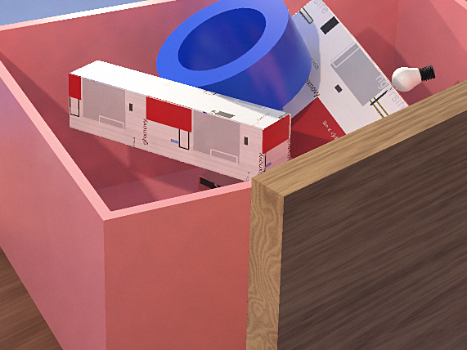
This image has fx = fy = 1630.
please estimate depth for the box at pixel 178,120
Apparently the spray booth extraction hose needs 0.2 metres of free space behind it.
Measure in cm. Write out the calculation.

True size ~ 5.7 cm
Edge pixels: (167, 157), (187, 85)
Size in pixels = sqrt((187 - 167)**2 + (157 - 85)**2) = 75 px
Distance from the camera = focal length * true size / size in pixels = 1630 * 5.7 / 75 = 123.9 cm
